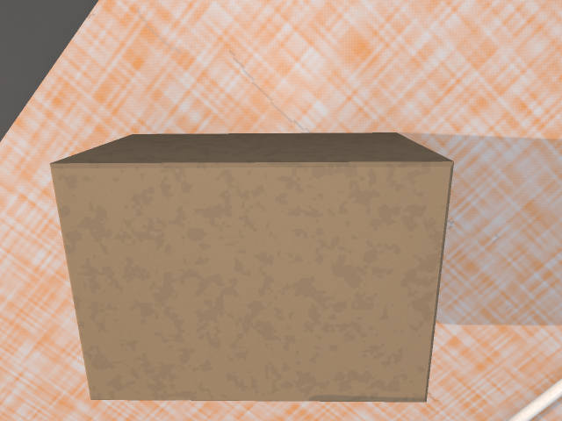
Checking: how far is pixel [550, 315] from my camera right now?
5.4 inches
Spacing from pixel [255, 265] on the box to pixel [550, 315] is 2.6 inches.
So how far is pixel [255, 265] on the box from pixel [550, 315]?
2.6 inches
